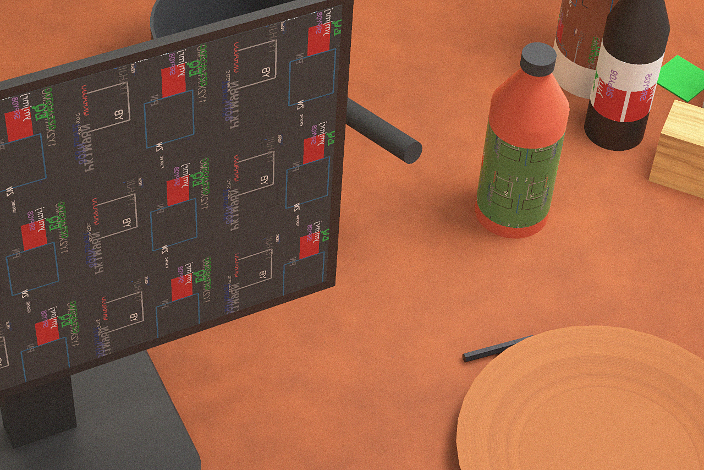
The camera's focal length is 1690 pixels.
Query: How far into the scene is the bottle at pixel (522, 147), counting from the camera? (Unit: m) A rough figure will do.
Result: roughly 1.5 metres
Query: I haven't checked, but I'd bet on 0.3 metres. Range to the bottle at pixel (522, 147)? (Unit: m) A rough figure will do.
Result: roughly 1.5 metres
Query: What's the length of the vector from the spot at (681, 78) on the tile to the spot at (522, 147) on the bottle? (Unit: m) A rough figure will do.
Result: roughly 0.3 metres
